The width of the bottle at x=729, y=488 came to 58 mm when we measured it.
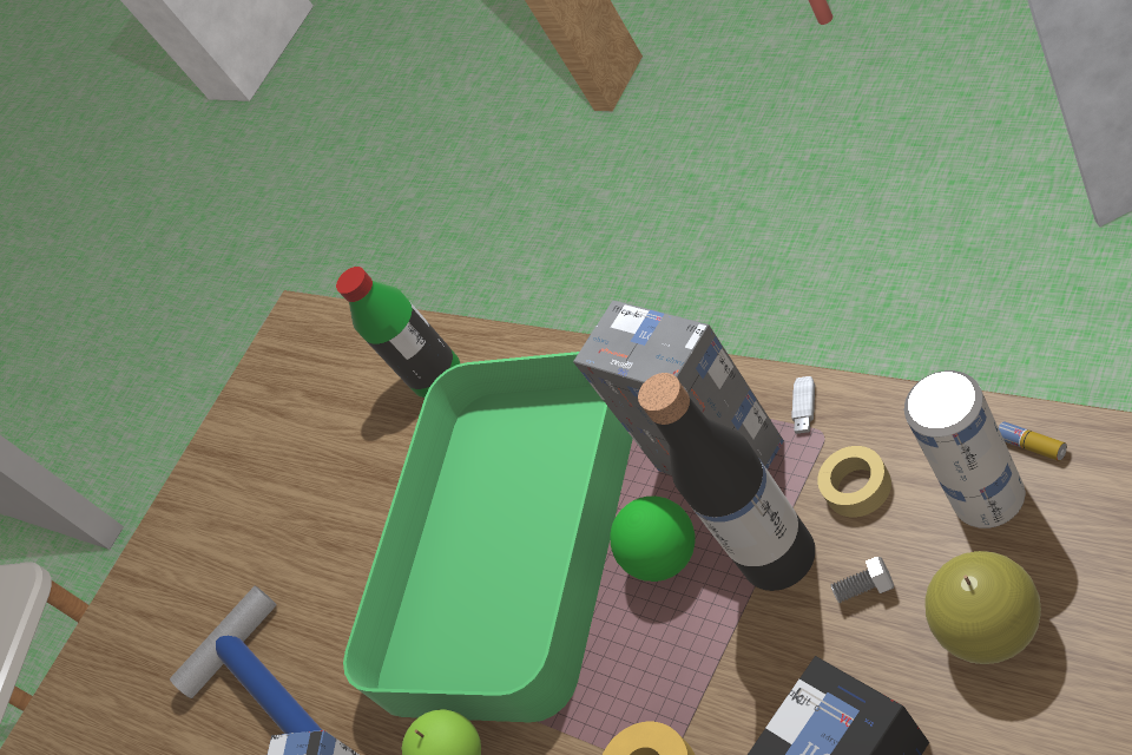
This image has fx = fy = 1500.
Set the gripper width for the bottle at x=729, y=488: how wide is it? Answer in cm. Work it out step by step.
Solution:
True span = 5.8 cm (from the question)
There's nothing to calculate: the width is 5.8 cm.
